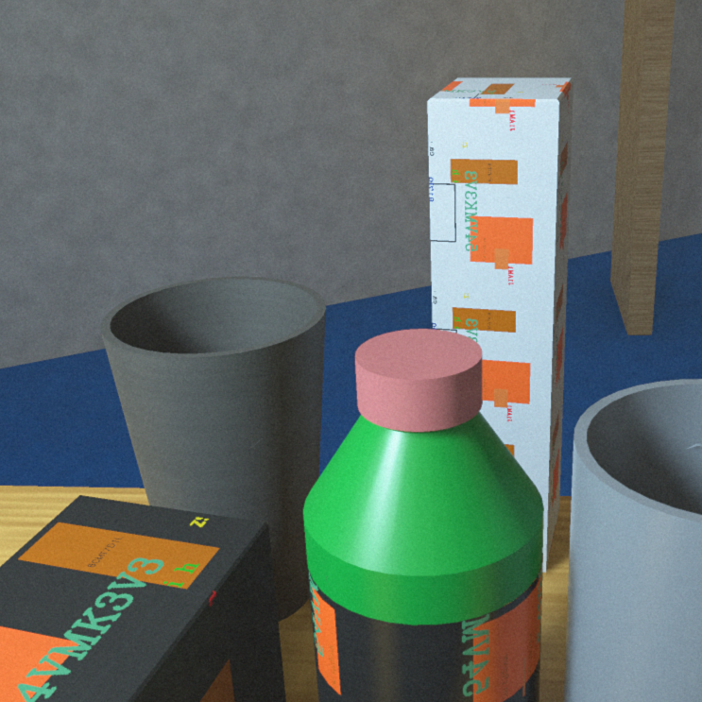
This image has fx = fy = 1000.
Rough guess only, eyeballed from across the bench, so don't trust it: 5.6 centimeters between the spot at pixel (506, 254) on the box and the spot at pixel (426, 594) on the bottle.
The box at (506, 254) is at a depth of 33.3 centimeters.
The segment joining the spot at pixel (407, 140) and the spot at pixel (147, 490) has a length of 276 centimeters.
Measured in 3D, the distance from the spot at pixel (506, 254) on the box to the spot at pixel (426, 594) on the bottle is 14.2 centimeters.
